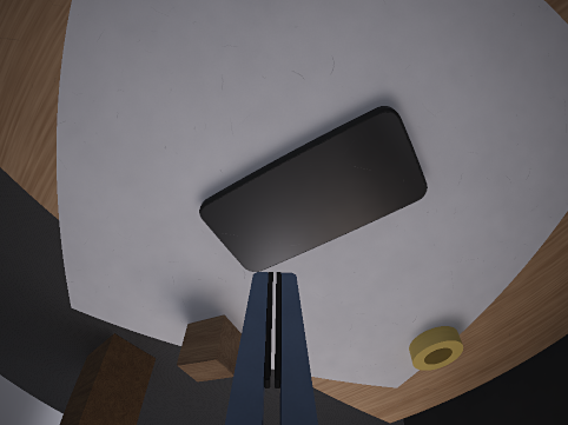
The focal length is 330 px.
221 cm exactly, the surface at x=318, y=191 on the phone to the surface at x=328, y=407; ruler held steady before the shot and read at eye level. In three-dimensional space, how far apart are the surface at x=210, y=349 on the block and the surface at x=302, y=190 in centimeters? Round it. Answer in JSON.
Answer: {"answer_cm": 14}
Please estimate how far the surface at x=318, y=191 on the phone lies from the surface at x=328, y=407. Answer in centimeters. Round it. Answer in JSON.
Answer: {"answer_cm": 221}
